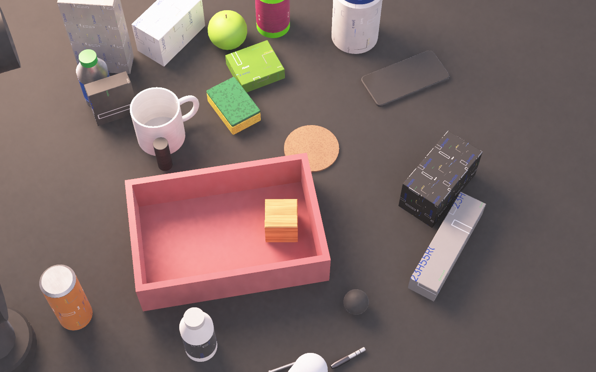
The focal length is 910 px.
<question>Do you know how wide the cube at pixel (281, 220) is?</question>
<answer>approximately 0.05 m</answer>
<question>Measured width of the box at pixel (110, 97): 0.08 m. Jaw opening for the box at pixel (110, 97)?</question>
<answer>0.08 m</answer>
